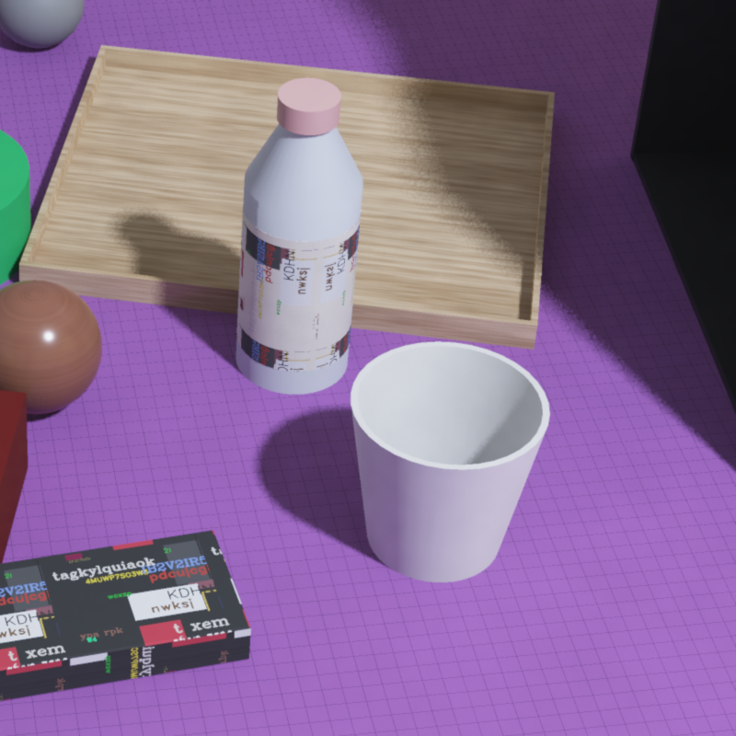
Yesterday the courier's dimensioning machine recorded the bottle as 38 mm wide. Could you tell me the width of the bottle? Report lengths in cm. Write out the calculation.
True size = 3.8 cm (as stated)
No estimate is needed, so the answer is 3.8 cm.
